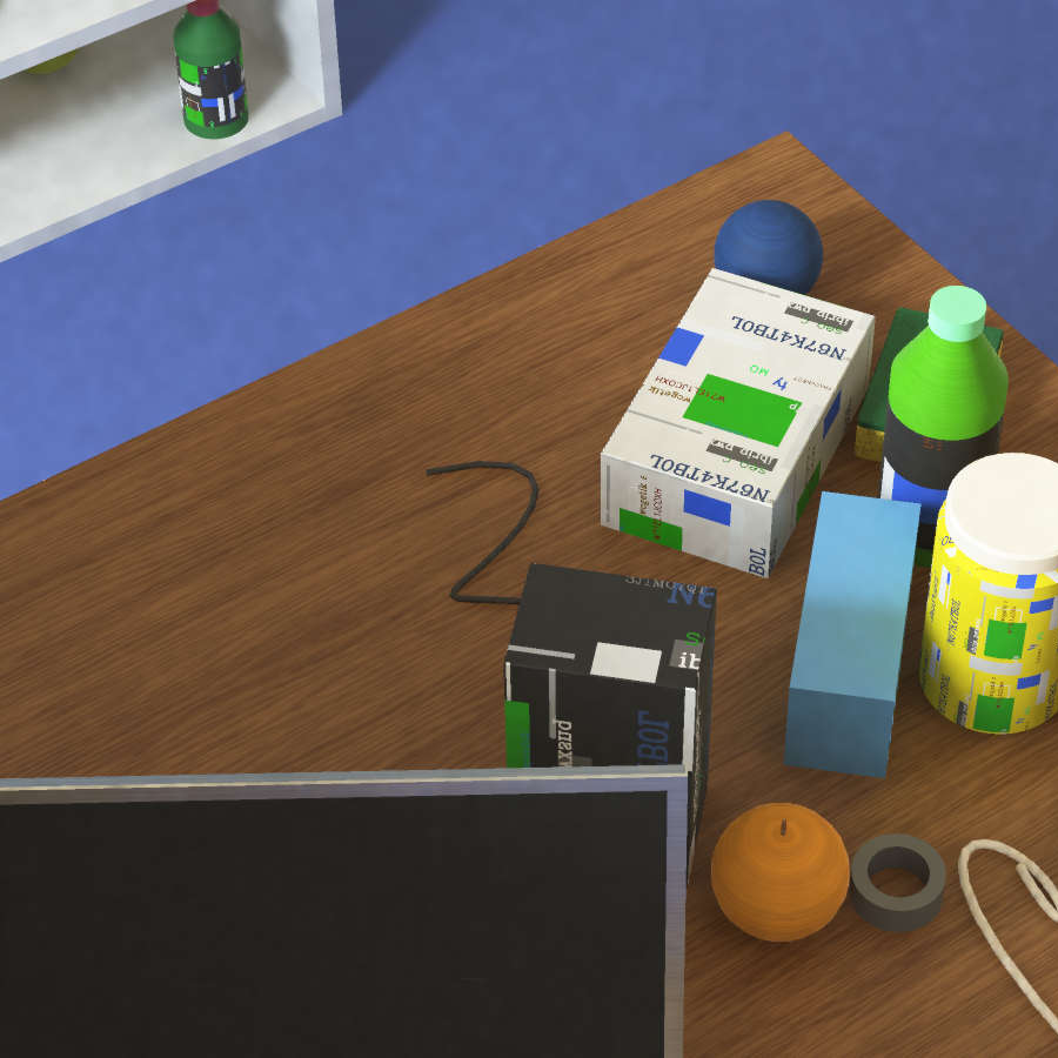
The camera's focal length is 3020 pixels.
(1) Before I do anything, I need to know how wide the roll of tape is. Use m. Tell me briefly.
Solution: In reality, the roll of tape is 0.05 m wide.
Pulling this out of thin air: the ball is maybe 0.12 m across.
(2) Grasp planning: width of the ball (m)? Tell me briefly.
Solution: For the ball, the width is 0.06 m.
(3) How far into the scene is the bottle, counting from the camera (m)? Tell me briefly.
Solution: The range from the camera to the bottle is 1.63 m.
